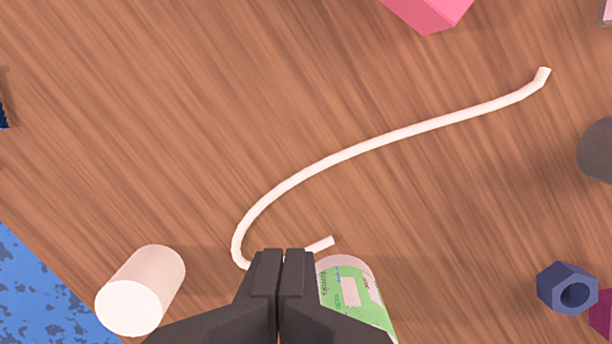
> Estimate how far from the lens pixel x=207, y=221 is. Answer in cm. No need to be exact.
24
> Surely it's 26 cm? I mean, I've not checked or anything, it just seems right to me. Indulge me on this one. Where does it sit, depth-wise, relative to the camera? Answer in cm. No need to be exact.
24
